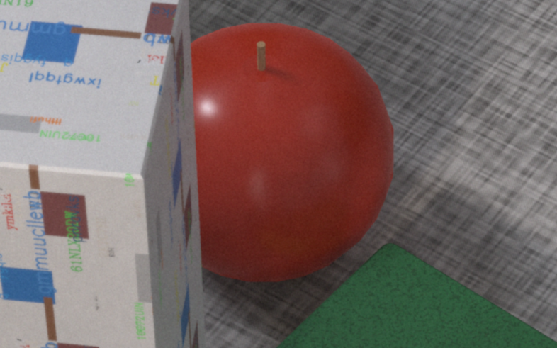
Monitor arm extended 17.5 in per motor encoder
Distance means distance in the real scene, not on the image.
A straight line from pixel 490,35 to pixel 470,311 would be 6 in long.
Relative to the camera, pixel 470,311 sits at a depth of 33.9 in.
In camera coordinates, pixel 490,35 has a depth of 38.7 in.
